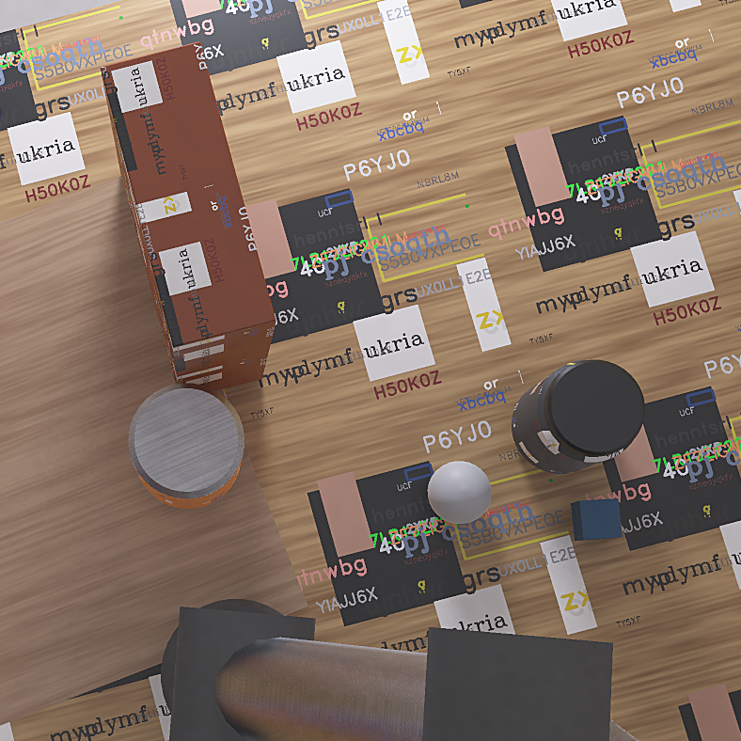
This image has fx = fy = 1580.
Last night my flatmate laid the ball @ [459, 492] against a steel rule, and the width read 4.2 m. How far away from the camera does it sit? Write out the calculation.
4.2 m can't be right, so I'll go by the picture.
Real span: about 4.2 cm
Edge pixels: (428, 492), (491, 492)
Span in pixels = 491 - 428 = 63 px
Distance = focal length * real span / span in pixels = 1580 * 4.2 / 63 = 105.3 cm
